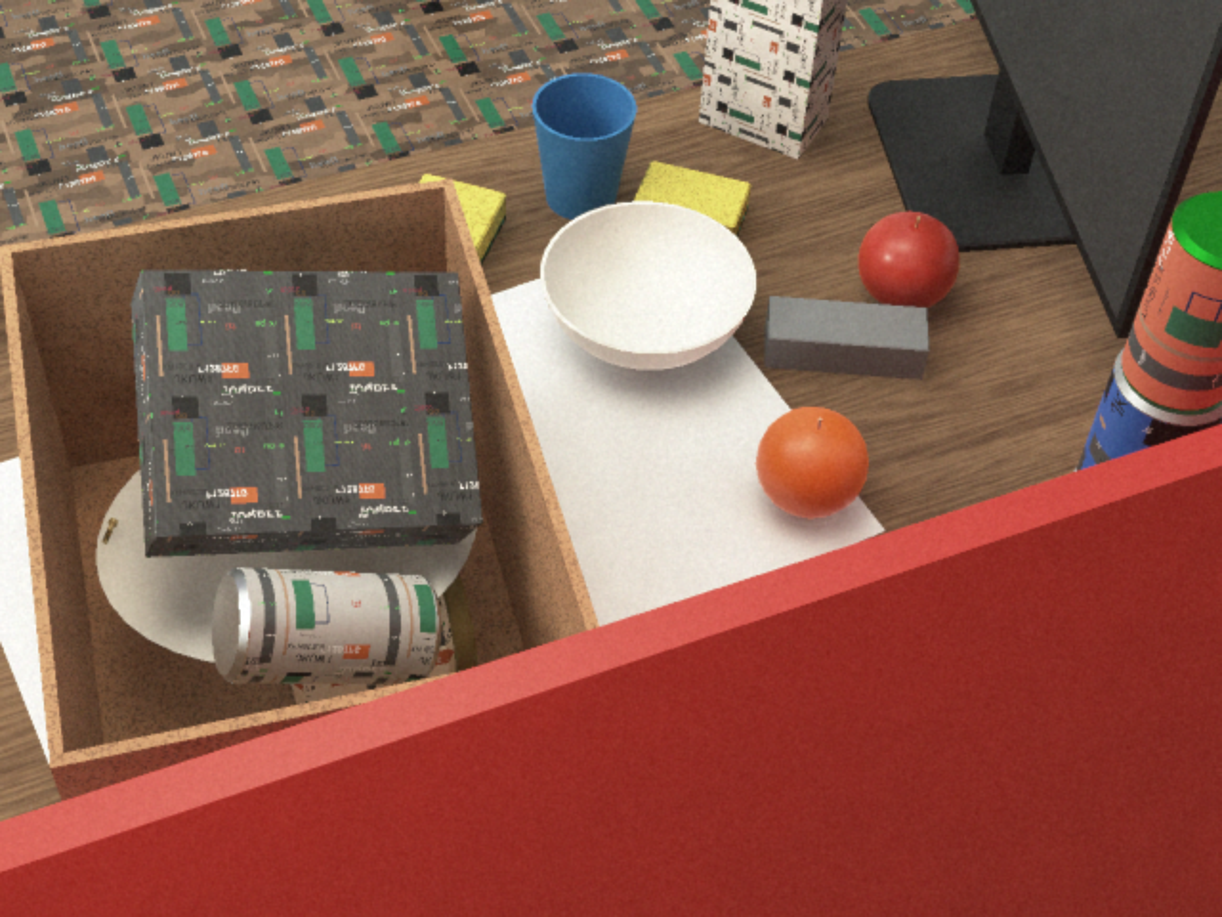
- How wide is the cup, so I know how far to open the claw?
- In reality, the cup is 75mm wide.
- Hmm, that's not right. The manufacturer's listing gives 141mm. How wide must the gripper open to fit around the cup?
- Measured across, the cup comes to 141mm.
